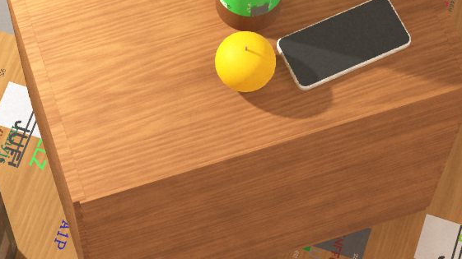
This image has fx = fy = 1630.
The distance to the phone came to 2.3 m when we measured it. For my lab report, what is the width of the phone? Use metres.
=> 0.09
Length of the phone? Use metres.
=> 0.18
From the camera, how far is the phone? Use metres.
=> 2.3
